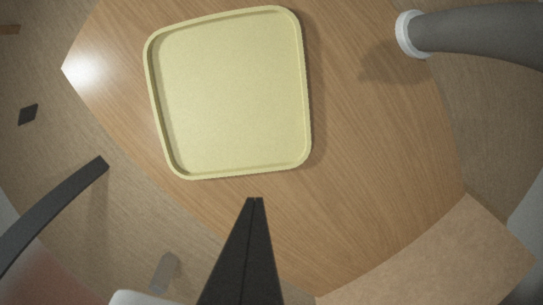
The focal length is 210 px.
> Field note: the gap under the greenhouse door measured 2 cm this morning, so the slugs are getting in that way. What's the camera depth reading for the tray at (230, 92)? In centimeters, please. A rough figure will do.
31 cm
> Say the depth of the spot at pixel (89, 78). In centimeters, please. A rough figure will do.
28 cm
